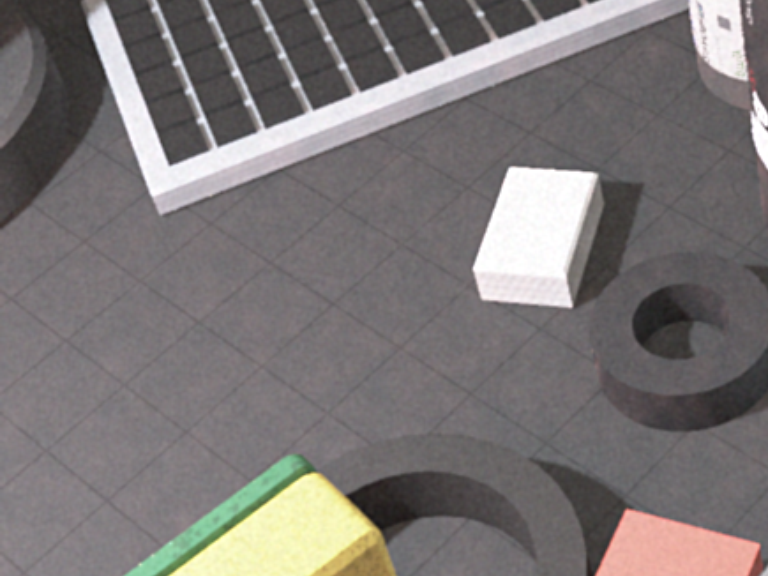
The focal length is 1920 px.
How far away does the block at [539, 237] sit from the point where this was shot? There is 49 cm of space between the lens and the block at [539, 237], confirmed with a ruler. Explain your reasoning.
Distance: about 49.0 cm, as given
No estimate is needed, so the answer is 49.0 cm.
